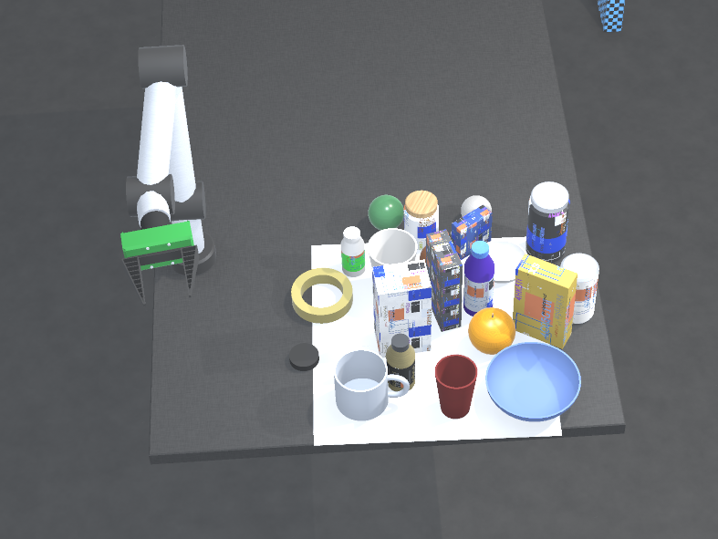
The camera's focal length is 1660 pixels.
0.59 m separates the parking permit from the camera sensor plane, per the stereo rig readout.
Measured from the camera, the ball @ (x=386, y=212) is 3.03 m away.
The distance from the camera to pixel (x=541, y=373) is 2.85 m.
